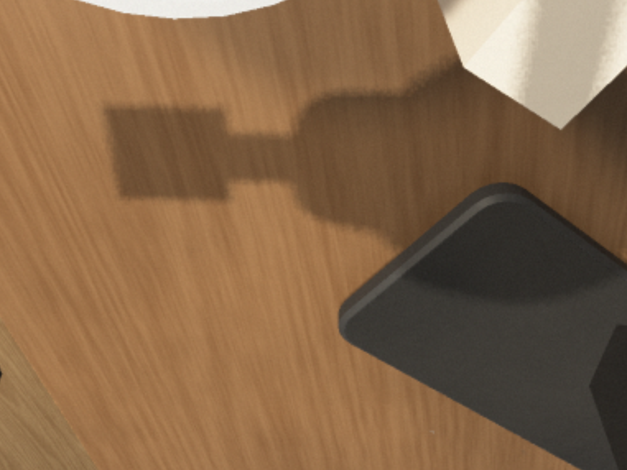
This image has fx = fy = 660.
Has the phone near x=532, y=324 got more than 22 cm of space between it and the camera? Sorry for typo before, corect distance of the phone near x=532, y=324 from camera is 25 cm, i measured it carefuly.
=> yes
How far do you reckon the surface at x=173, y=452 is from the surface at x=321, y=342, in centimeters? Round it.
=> 11
